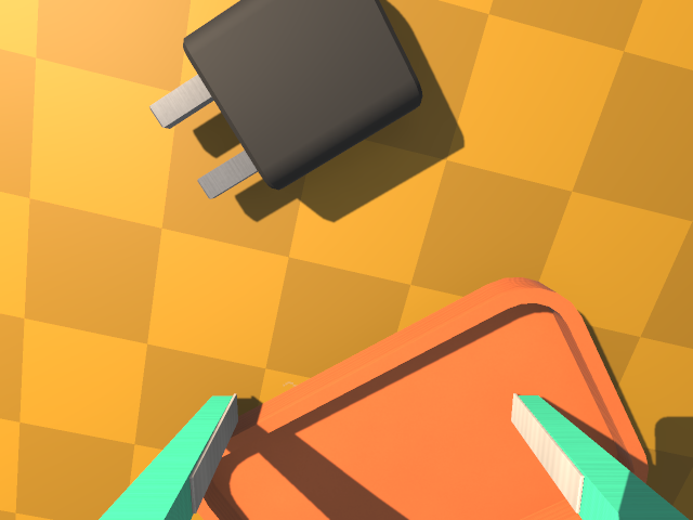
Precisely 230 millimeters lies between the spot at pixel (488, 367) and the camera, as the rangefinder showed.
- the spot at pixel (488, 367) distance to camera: 230 millimeters.
